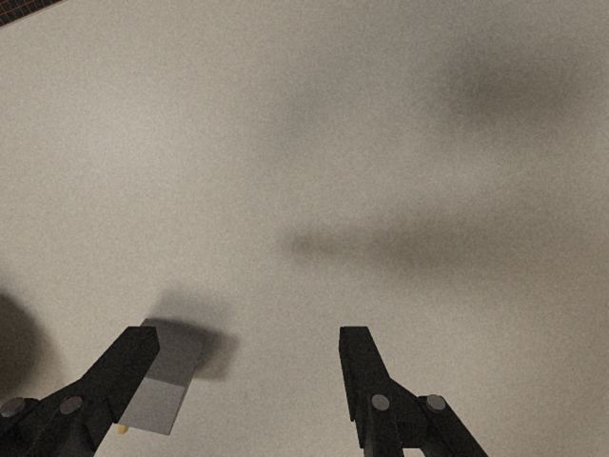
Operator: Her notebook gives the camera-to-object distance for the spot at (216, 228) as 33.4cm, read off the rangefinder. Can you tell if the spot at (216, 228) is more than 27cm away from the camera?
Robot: Yes
